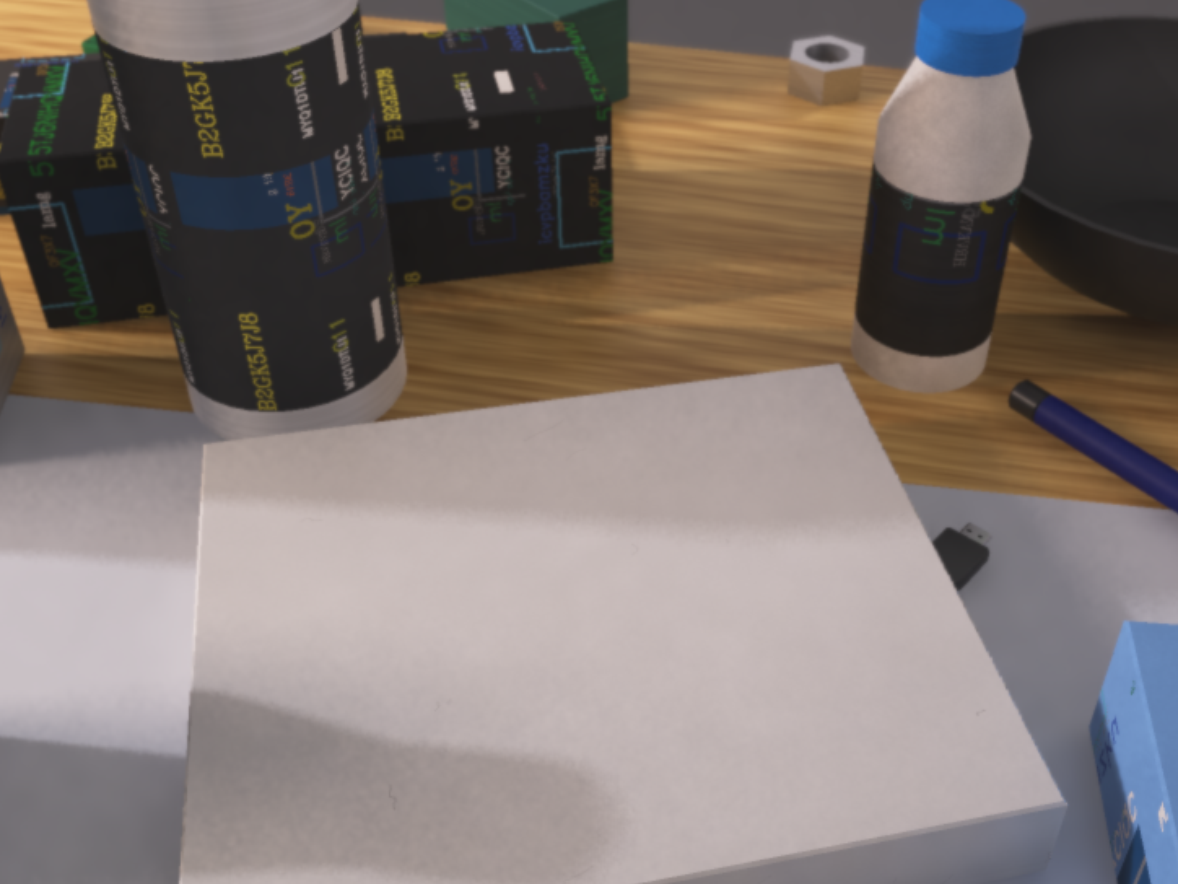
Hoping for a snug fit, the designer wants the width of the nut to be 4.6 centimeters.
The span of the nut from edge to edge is 3.2 centimeters.
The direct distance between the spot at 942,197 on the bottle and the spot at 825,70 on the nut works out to 20.9 centimeters.
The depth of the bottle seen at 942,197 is 41.2 centimeters.
